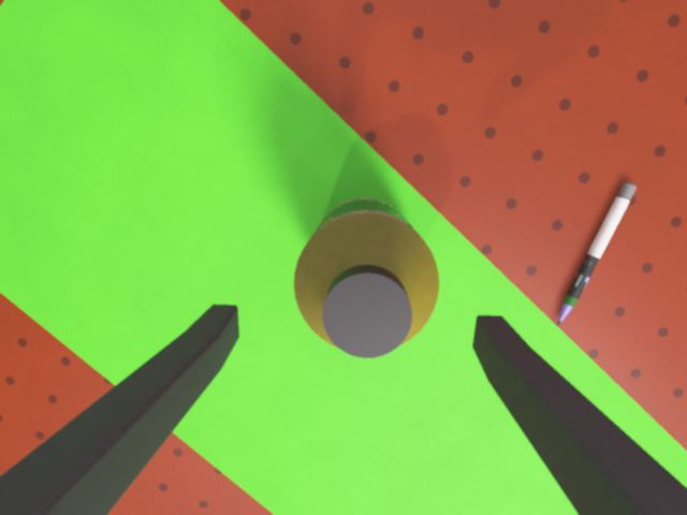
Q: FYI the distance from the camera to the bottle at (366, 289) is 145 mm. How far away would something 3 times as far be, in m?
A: 0.435
